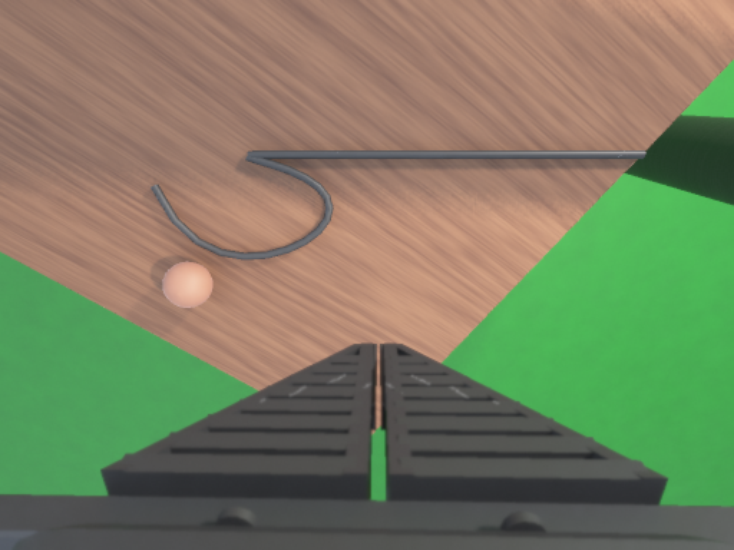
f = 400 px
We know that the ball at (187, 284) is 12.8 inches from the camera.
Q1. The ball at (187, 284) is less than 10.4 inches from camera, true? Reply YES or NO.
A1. NO.

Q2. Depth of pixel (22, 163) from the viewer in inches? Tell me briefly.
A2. Depth: 12.8 inches.

